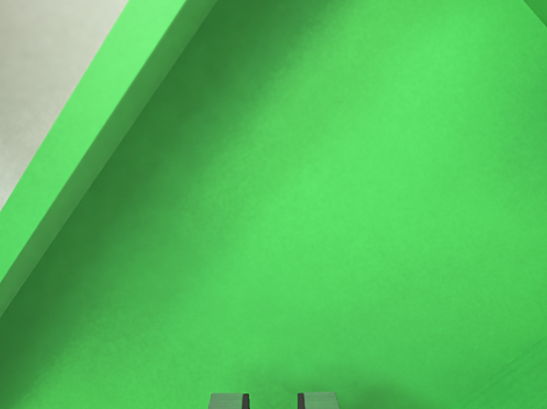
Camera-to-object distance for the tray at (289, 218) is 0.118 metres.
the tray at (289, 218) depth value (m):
0.118
